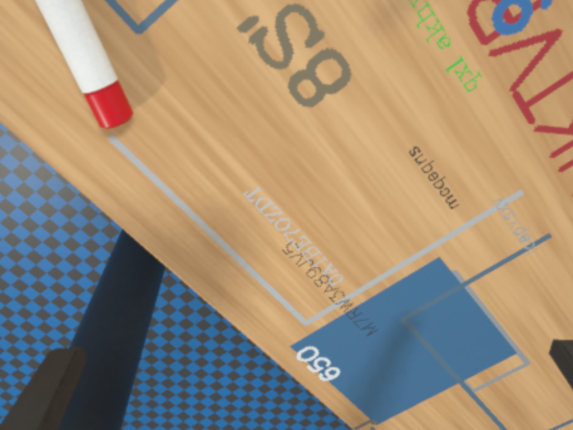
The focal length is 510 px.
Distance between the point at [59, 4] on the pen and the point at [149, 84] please Just about 3.1 centimeters.
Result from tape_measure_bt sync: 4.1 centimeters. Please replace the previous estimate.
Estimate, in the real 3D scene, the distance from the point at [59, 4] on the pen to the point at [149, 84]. The answer is 4.1 centimeters.
